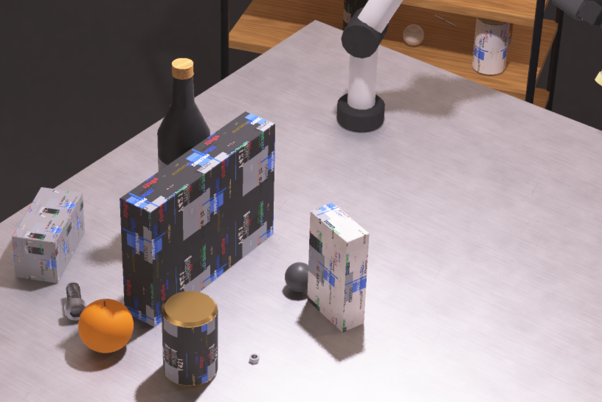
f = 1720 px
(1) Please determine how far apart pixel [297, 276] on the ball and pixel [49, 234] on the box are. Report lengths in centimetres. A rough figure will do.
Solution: 36 cm
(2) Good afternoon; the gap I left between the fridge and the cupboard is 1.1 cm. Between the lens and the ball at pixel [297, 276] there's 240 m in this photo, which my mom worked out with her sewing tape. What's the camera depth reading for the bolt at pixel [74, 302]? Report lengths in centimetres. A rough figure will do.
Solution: 240 cm
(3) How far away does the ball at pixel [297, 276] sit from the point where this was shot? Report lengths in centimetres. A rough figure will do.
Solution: That 240 m doesn't fit this picture. I'd estimate 245 cm.
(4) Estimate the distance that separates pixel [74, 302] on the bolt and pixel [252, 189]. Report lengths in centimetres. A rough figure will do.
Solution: 31 cm
